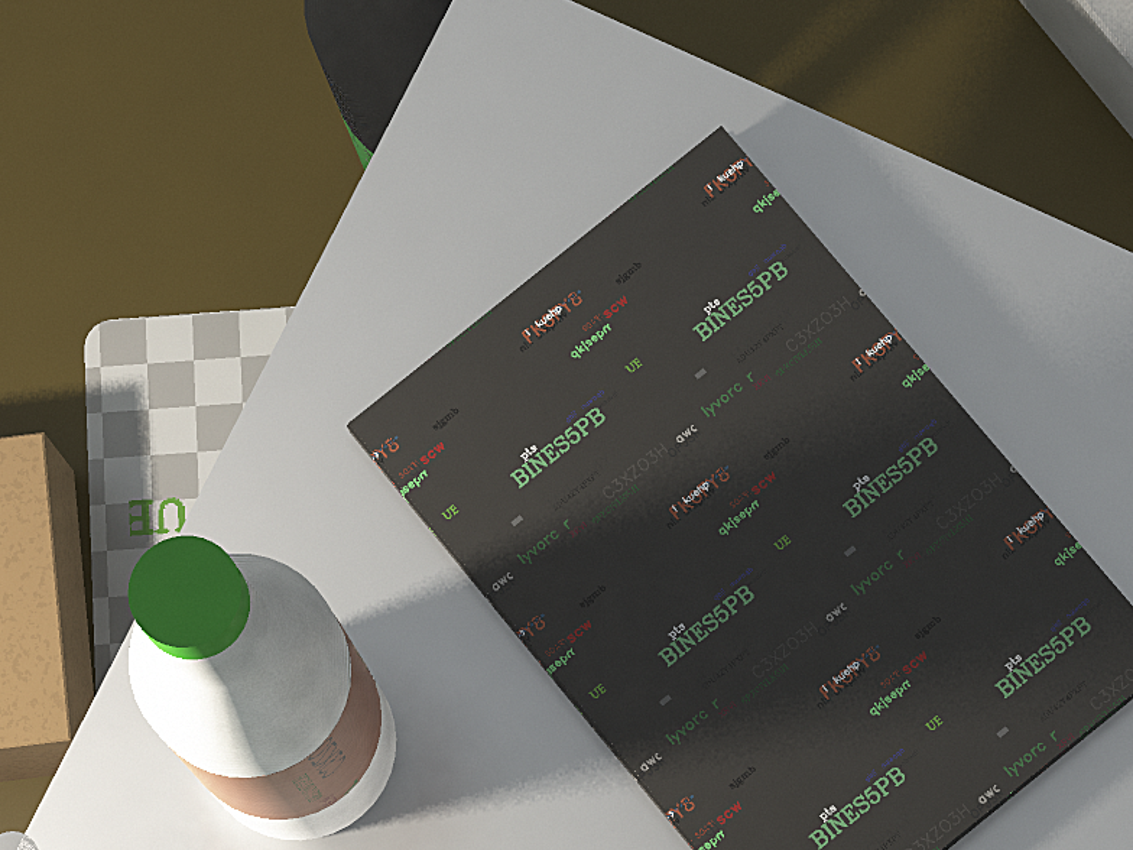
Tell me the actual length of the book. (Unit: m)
0.22 m.
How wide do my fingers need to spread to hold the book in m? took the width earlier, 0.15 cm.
I think there's been a mix-up: it looks like 0.15 m, not 0.15 cm.
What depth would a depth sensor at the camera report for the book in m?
1.57 m.
